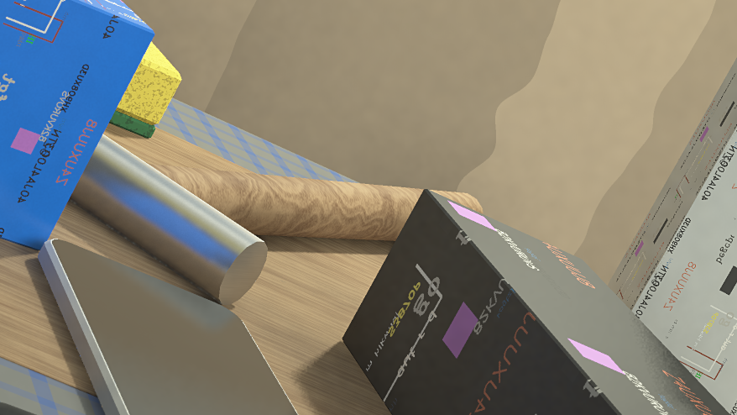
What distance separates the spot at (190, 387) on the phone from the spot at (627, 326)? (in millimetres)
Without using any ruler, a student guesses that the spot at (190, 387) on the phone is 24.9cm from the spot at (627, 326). 185 mm
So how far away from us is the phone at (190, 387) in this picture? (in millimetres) 767 mm
